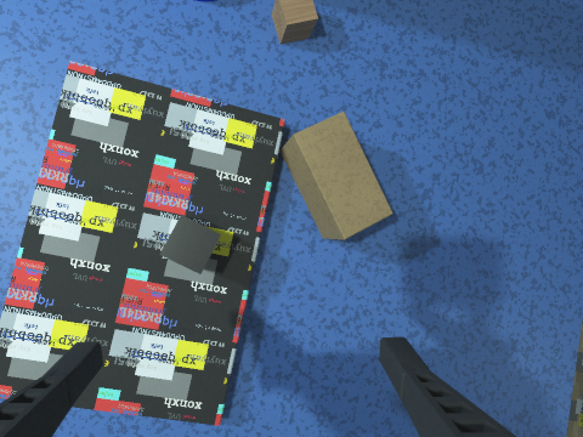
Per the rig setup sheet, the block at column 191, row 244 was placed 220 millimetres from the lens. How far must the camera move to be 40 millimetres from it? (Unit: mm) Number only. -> 180
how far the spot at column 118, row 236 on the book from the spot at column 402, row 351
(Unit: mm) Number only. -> 213
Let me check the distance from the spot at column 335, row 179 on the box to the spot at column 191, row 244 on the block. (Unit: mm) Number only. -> 117
